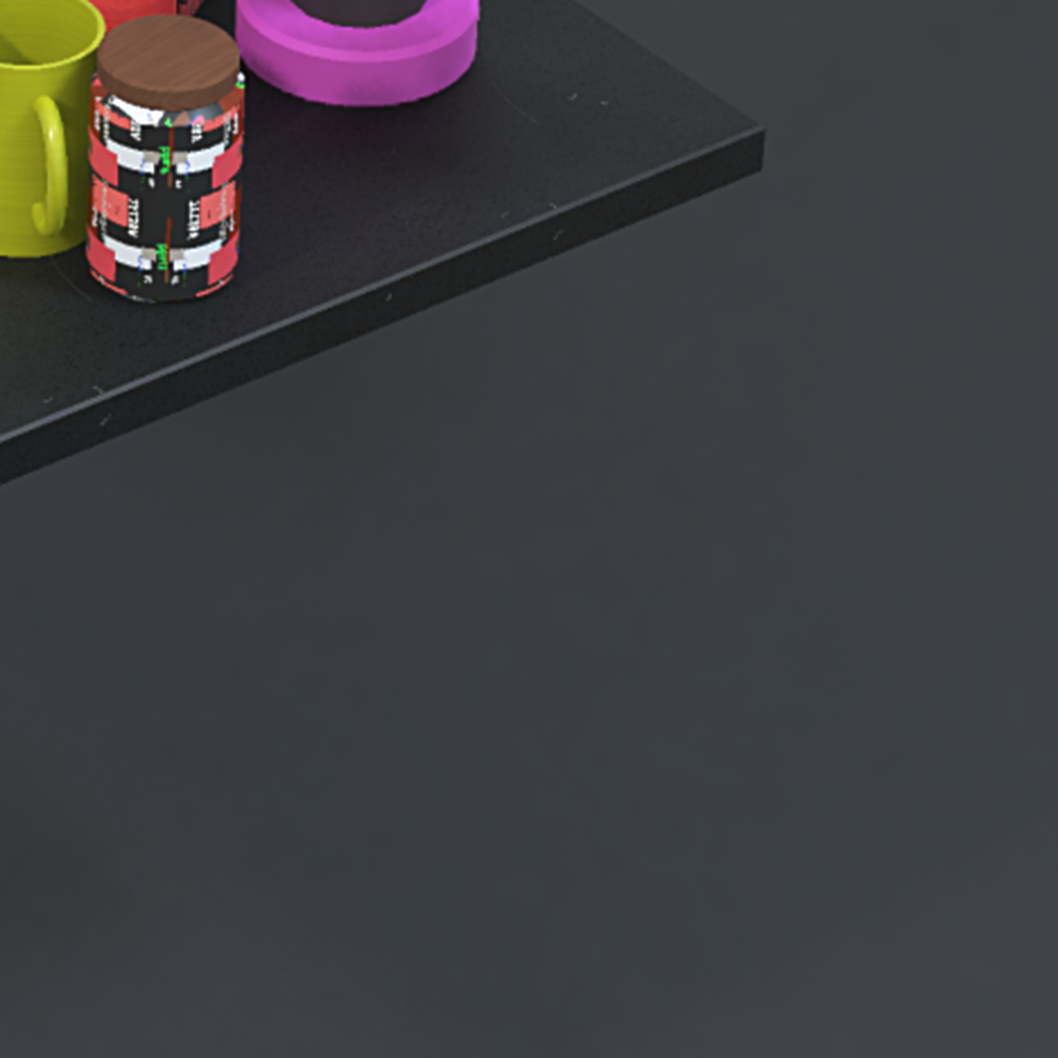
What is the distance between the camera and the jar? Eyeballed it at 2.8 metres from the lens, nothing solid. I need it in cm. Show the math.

Physical size ≈ 7.5 cm
Edge pixels: (88, 156), (239, 160)
Size in the image = sqrt((239 - 88)^2 + (160 - 156)^2) = 151 px
Focal length ≈ 6500 px
Depth = focal length * physical size / size in the image = 6500 * 7.5 / 151 = 322.8 cm
